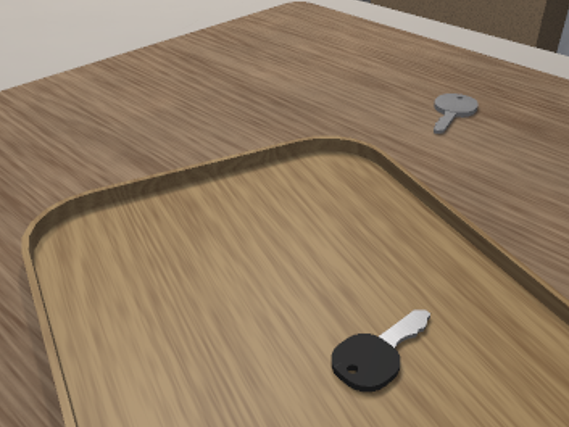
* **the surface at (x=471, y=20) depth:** 130.5 centimetres.
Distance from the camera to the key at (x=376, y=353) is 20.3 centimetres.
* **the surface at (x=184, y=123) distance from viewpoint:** 36.7 centimetres.
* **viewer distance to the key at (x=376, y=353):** 20.3 centimetres.
